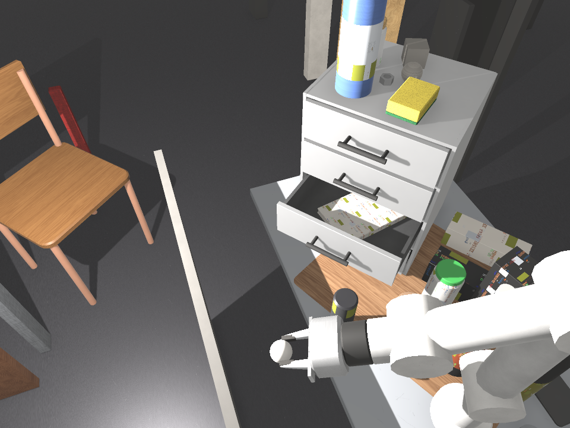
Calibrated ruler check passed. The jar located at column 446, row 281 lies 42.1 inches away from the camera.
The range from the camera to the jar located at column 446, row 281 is 42.1 inches.
